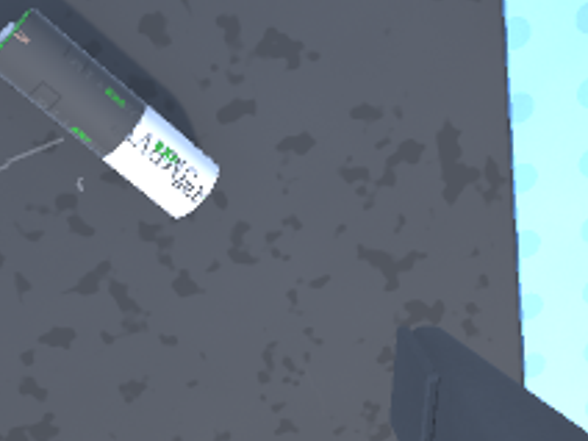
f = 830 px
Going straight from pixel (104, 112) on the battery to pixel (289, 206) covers 5.1 centimeters.
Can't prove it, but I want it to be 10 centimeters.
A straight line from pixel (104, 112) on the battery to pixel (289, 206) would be 5.1 centimeters long.
